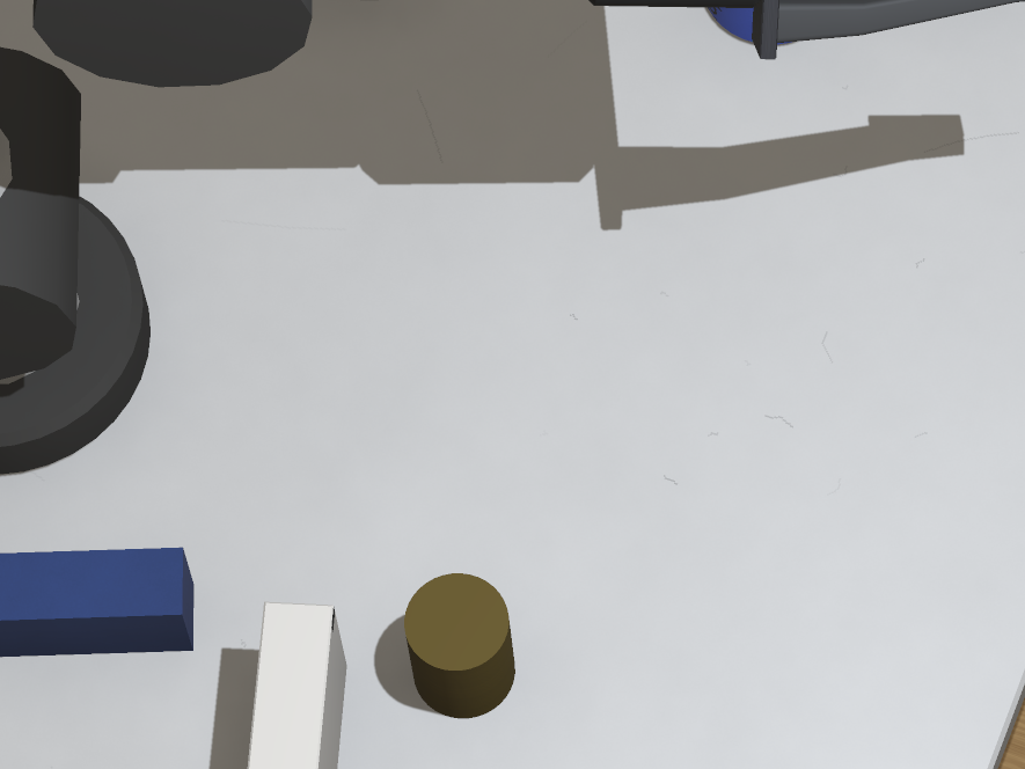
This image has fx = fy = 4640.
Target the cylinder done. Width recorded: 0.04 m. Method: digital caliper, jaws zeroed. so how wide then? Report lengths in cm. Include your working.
Actual span ≈ 4.0 cm, as given
There's nothing to calculate: the width is 4.0 cm.
